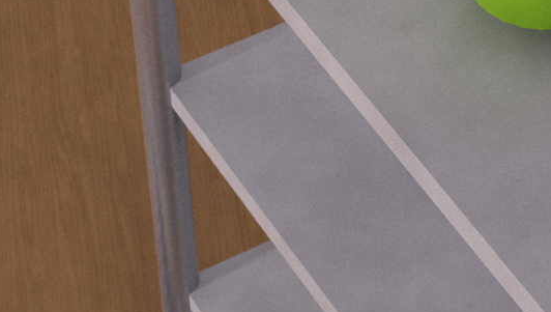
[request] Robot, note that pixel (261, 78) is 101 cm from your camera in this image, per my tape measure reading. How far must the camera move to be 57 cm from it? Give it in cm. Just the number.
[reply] 44
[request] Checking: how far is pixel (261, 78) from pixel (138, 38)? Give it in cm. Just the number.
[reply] 6
